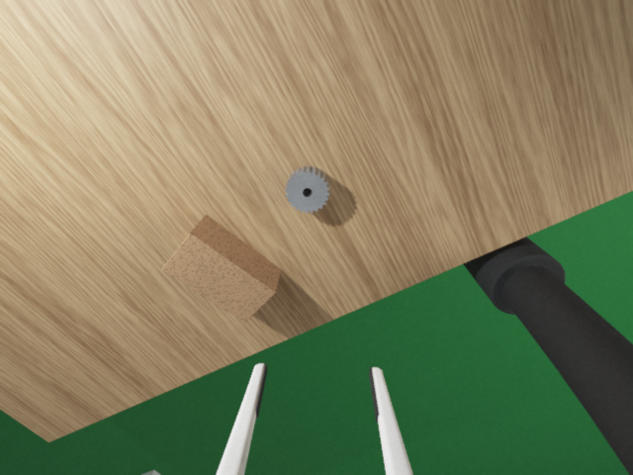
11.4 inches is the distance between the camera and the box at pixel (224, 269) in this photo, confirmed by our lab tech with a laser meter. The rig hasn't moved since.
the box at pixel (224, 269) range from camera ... 11.4 inches.
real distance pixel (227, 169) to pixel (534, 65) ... 10.4 inches.
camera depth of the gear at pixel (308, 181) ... 10.9 inches.
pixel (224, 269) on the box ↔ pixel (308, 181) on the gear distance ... 4.3 inches.
